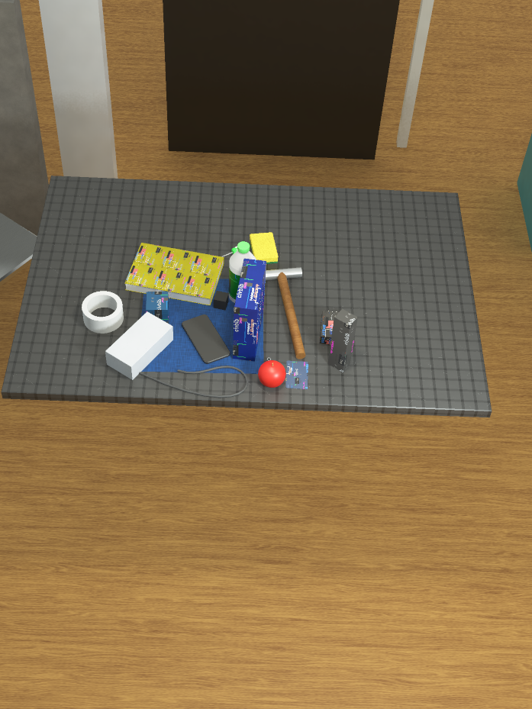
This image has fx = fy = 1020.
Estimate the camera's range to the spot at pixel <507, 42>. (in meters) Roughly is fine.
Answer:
5.1
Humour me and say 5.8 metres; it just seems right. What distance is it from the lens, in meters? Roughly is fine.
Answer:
5.1
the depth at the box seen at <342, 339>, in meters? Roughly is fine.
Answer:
2.4
